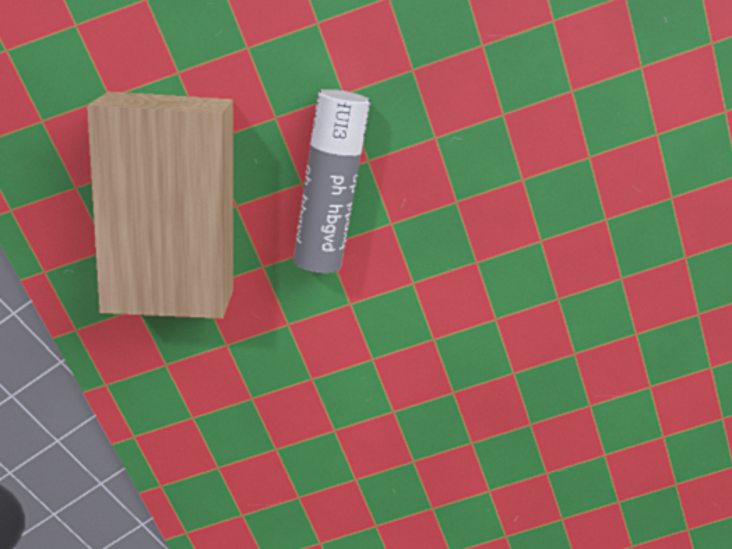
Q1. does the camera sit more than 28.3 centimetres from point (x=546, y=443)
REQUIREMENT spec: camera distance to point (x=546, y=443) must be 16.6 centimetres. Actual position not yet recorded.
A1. Yes

